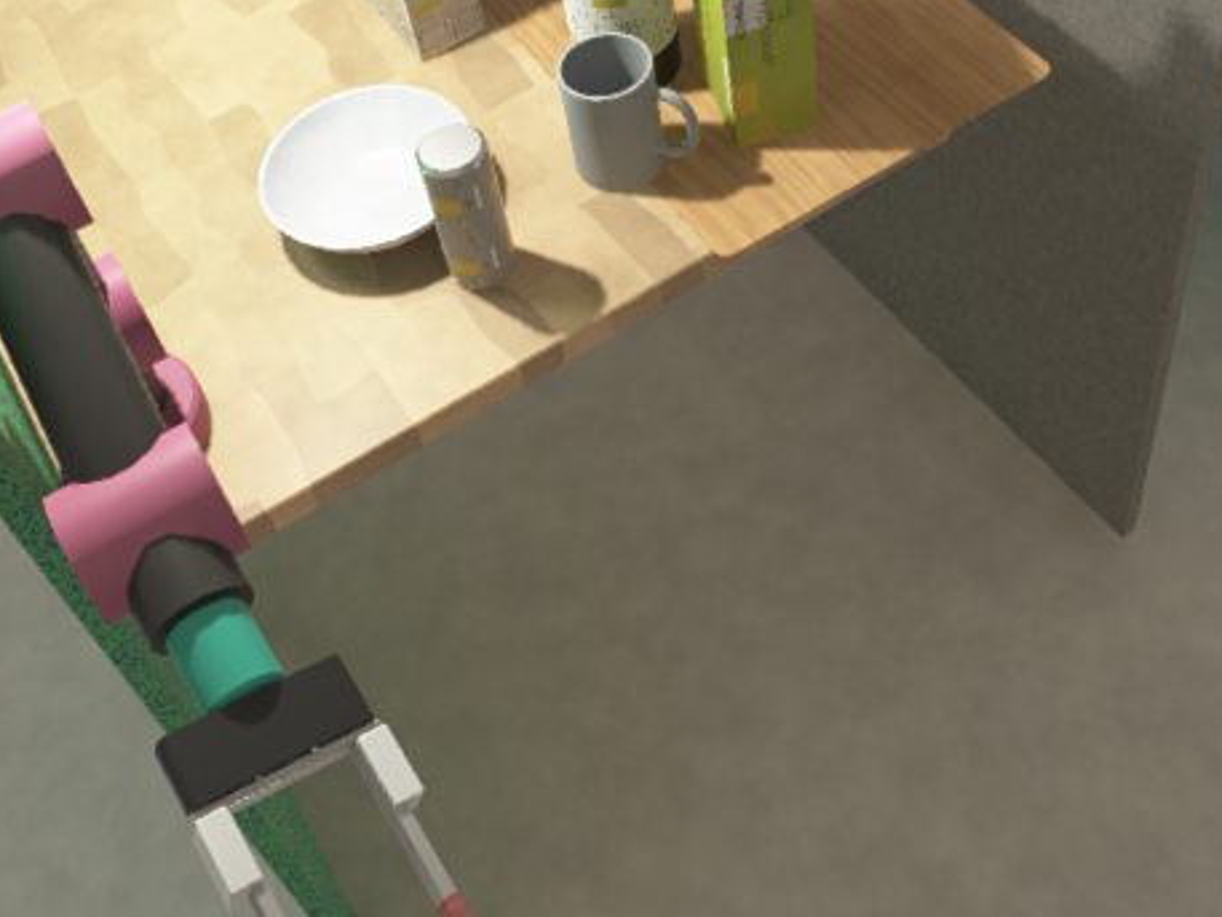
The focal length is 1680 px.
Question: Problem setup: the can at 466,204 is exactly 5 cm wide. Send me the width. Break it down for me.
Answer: Real size = 5.0 cm (given)
So the width is 5.0 cm.
